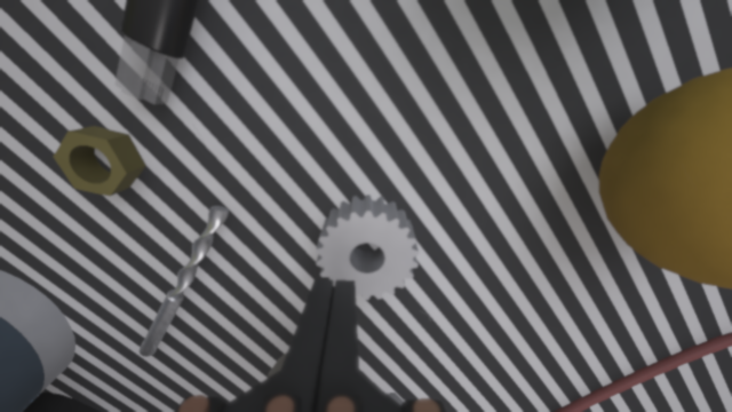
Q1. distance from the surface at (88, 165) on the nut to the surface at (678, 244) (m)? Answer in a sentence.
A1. The straight-line distance between the surface at (88, 165) on the nut and the surface at (678, 244) is 0.172 meters.

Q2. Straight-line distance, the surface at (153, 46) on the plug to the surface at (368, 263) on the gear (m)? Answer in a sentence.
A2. The vector from the surface at (153, 46) on the plug to the surface at (368, 263) on the gear has a length of 0.092 meters.

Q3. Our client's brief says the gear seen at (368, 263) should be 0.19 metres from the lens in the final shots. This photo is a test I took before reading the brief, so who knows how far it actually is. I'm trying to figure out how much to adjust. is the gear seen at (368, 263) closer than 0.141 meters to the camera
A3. yes

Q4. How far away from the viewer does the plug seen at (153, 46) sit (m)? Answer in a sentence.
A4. Along the camera's viewing axis, the plug seen at (153, 46) is 0.085 meters out.

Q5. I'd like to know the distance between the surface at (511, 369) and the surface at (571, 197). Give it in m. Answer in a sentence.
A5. Measured in 3D, the distance from the surface at (511, 369) to the surface at (571, 197) is 0.087 meters.

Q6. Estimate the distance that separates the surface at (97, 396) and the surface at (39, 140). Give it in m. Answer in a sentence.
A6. Taking depth into account, the surface at (97, 396) and the surface at (39, 140) are 0.129 meters apart.

